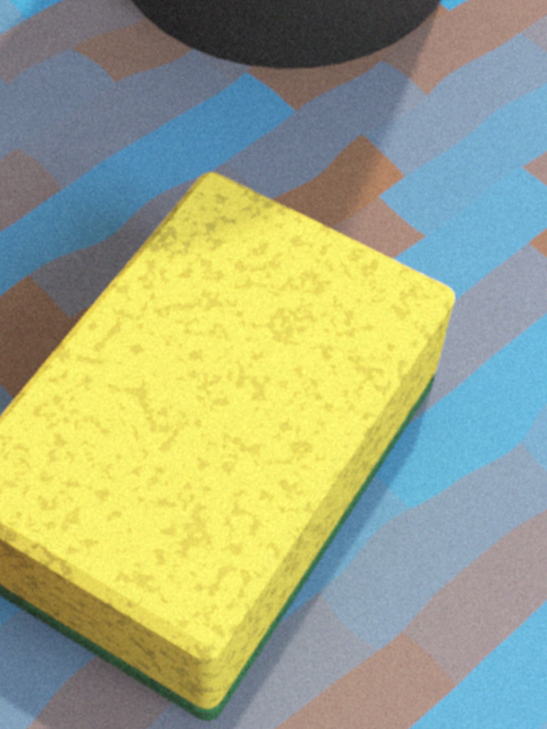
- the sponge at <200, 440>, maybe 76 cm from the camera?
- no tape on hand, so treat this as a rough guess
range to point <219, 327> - 25.7 cm
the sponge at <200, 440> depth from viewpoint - 24.4 cm
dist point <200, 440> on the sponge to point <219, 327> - 2.4 cm
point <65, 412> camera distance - 24.6 cm
